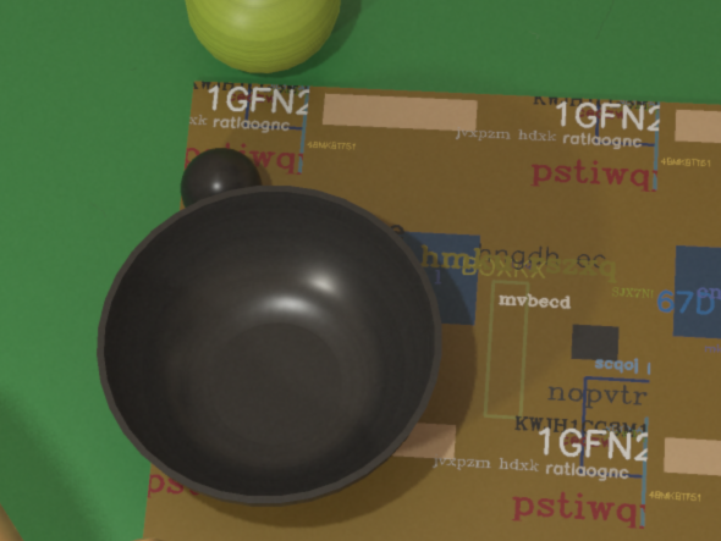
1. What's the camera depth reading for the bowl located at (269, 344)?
46.3 inches, roughly.
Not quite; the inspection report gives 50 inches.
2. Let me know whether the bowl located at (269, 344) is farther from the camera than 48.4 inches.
yep
